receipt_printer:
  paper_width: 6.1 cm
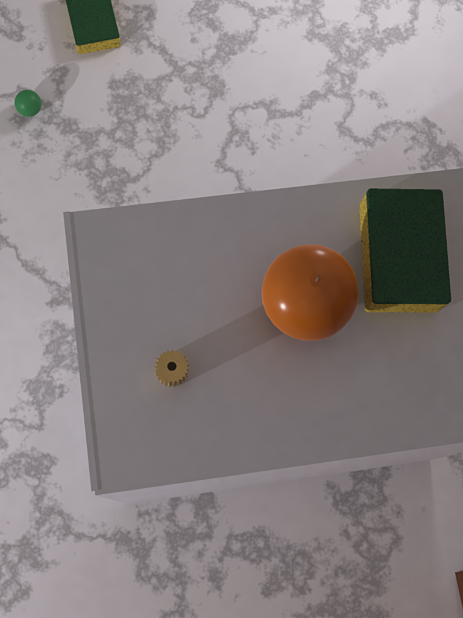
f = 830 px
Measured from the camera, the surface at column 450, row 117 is 130 cm away.
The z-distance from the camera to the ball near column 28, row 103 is 122 cm.
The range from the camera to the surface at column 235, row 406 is 72 cm.
